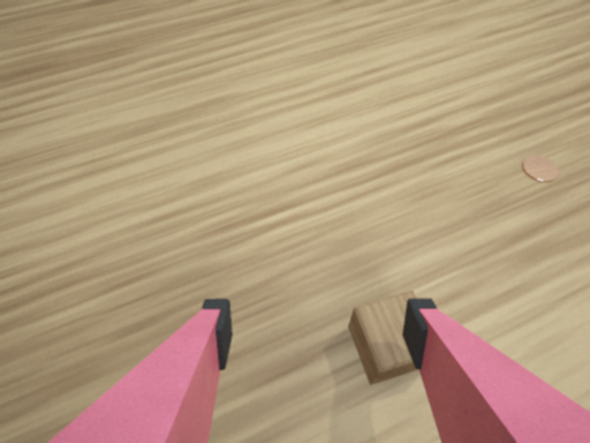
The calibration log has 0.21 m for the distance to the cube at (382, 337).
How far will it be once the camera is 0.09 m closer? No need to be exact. 0.12 m
